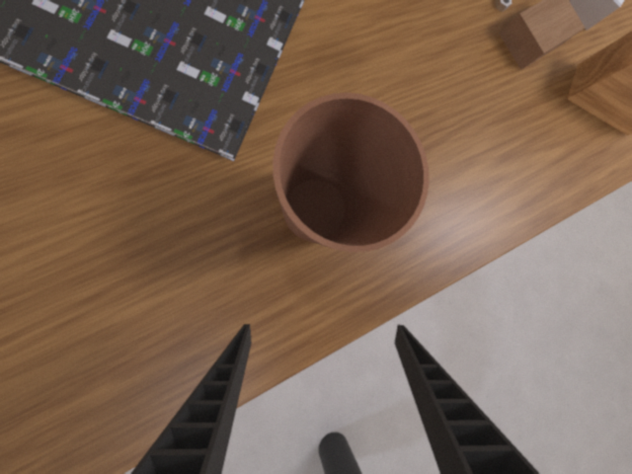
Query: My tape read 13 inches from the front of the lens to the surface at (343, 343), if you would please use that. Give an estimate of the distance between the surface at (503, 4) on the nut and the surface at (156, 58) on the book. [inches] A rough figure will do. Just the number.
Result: 19
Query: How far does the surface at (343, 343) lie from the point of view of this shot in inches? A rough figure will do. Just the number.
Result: 13
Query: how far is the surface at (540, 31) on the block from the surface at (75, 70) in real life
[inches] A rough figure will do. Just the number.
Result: 22
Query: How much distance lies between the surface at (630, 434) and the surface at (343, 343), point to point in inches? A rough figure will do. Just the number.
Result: 82
